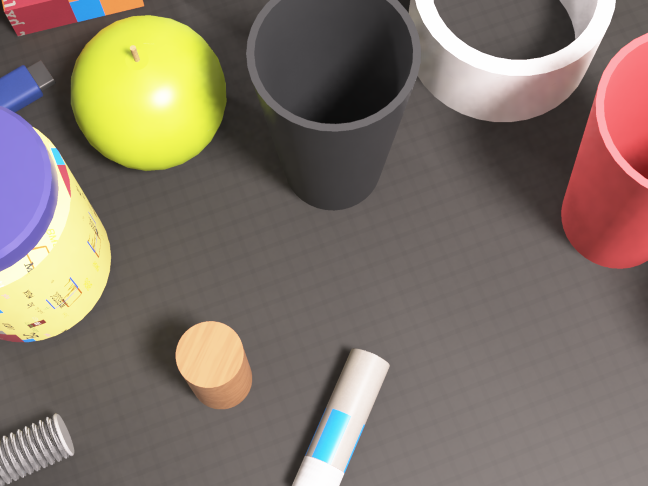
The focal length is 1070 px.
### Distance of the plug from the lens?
50.9 centimetres

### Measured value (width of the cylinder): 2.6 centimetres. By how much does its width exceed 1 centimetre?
1.6 centimetres

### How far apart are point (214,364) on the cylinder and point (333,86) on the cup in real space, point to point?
13.9 centimetres

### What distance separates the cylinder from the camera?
42.6 centimetres

